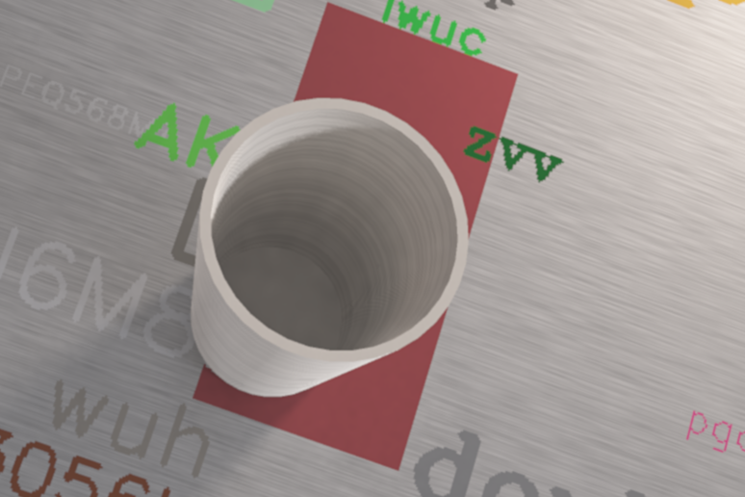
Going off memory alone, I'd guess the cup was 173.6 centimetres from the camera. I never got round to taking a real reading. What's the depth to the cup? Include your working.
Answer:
Actual size ≈ 8.2 cm
Endpoints: (193, 290), (454, 178)
Size in pixels = √((454 - 193)² + (290 - 178)²) = 284 px
Focal length ≈ 1820 px
Depth = focal length · actual size / size in pixels = 1820 · 8.2 / 284 = 52.5 cm
